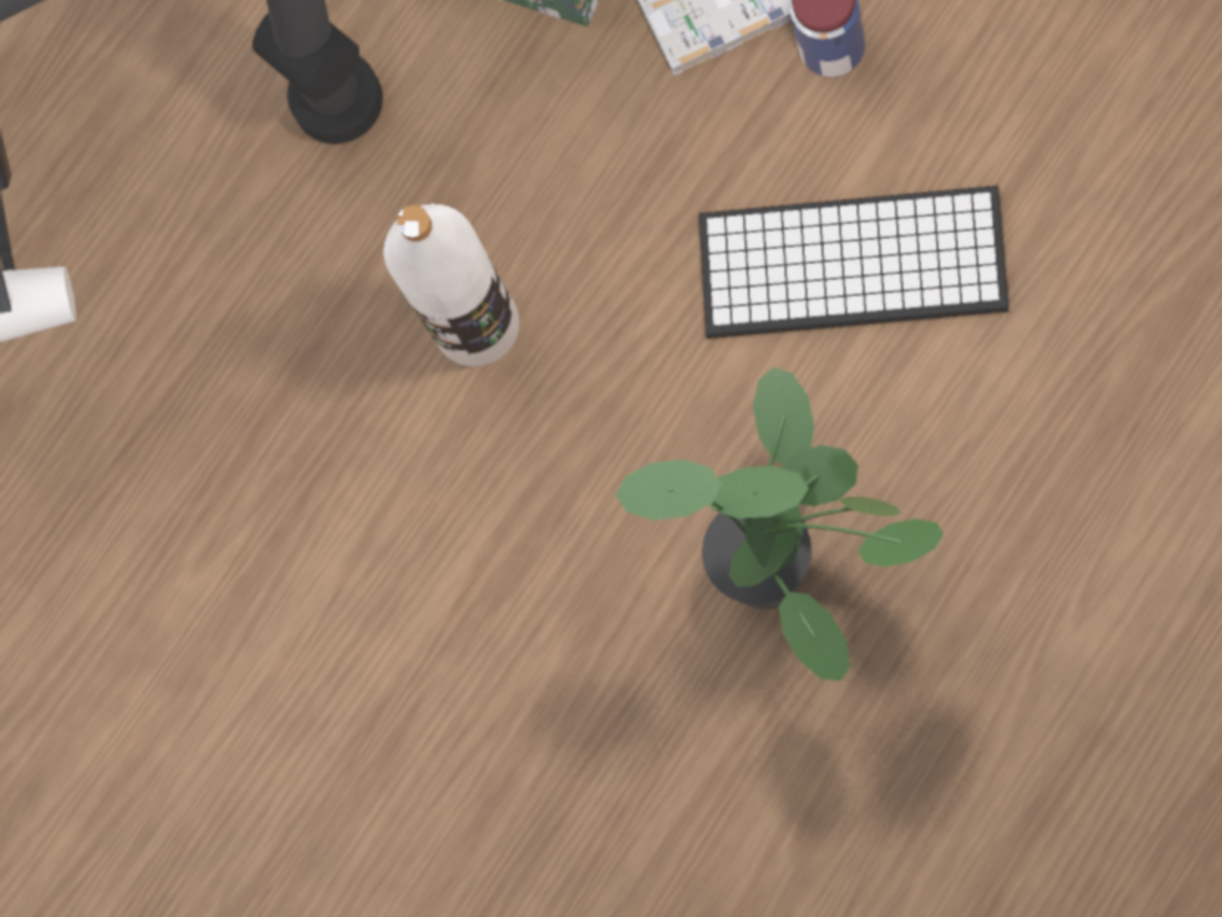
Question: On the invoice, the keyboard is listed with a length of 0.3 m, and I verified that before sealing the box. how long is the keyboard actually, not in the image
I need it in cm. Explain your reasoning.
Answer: Physical size = 30.0 cm (given)
There's nothing to calculate: the length is 30.0 cm.
